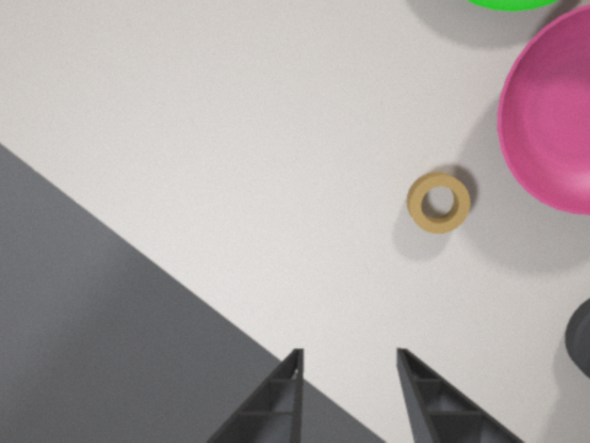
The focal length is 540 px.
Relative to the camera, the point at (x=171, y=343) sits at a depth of 1.26 meters.
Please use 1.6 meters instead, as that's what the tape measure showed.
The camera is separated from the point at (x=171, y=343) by 1.6 meters.
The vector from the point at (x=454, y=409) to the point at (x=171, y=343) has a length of 1.5 meters.
